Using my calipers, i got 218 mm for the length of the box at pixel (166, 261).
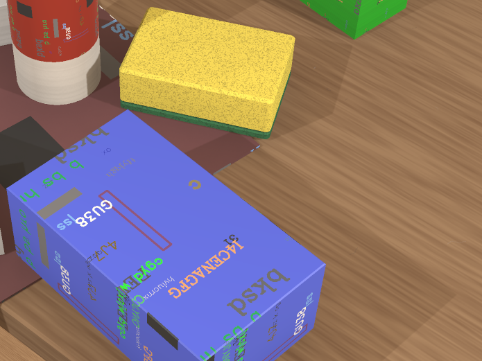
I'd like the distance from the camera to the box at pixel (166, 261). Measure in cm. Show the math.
True span ≈ 21.8 cm (from the question)
Endpoints: (58, 154), (277, 357)
Span in pixels = √((277 - 58)² + (357 - 154)²) = 299 px
Focal length ≈ 1150 px
Distance = focal length × true span / span in pixels = 1150 × 21.8 / 299 = 83.8 cm
